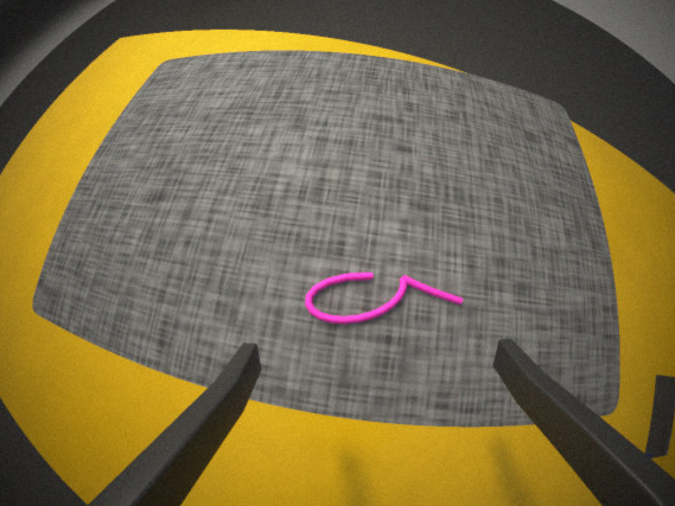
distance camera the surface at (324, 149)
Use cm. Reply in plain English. That's 24.8cm.
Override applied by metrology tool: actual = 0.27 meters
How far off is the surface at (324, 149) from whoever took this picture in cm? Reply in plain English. That's 27cm.
